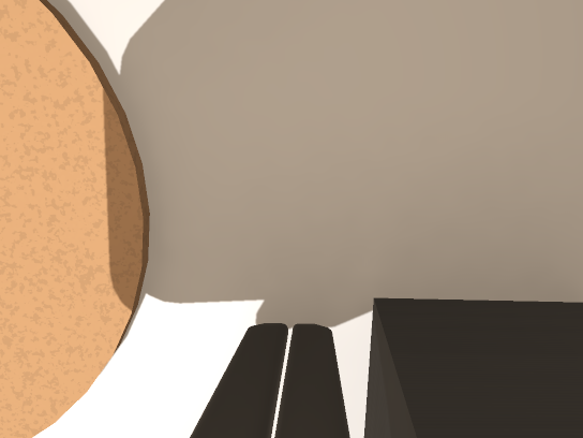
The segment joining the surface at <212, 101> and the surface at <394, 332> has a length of 5 centimeters.
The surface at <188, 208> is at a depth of 9.8 centimeters.
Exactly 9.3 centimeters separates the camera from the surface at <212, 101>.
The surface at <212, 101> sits 9.3 centimeters from the camera.
